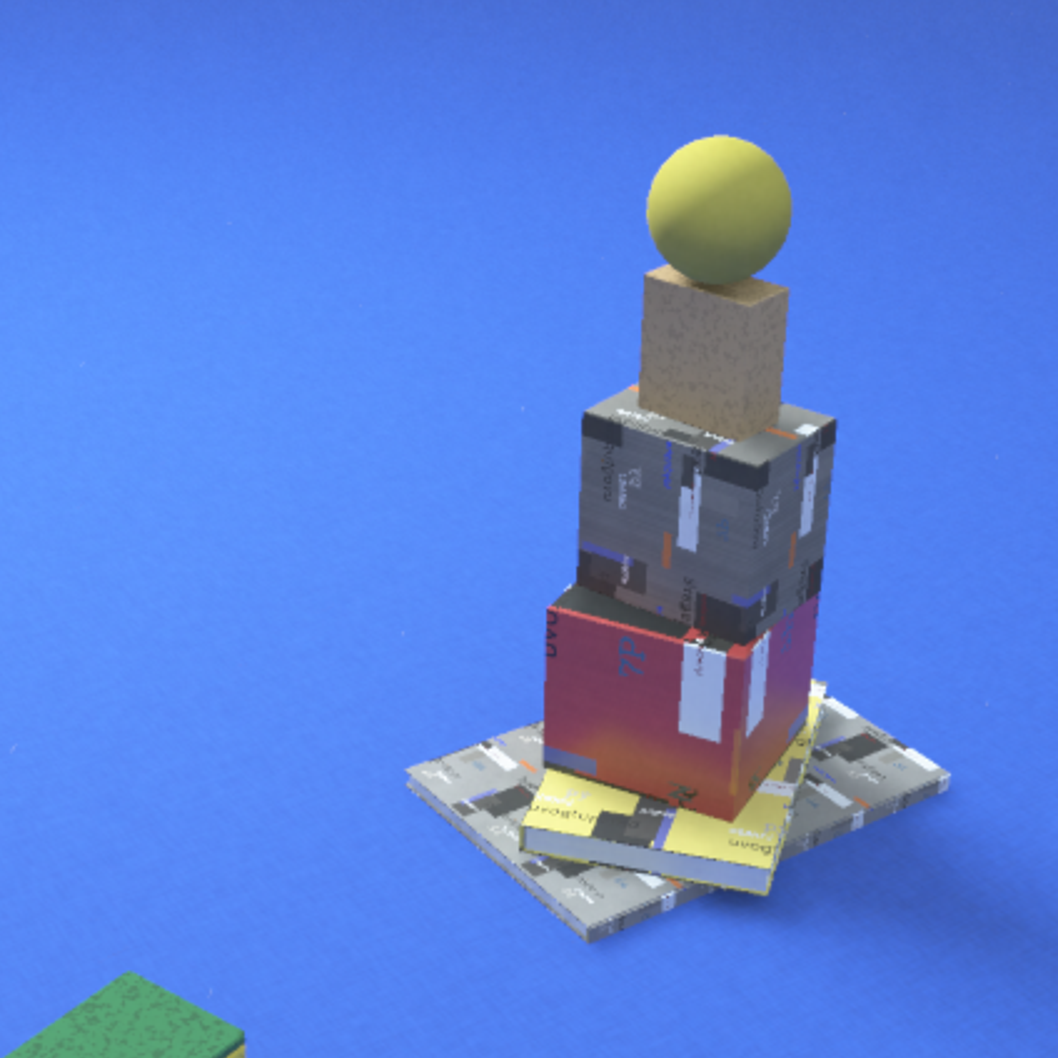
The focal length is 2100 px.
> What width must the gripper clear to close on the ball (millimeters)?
65 mm.
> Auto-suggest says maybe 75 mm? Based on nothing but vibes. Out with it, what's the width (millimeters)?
65 mm.
